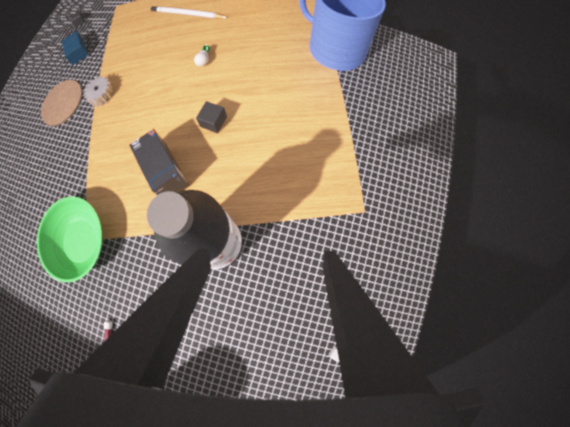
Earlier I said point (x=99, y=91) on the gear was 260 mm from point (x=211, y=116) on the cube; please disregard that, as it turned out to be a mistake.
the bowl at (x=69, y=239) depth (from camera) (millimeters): 372
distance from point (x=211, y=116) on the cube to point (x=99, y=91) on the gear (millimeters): 194
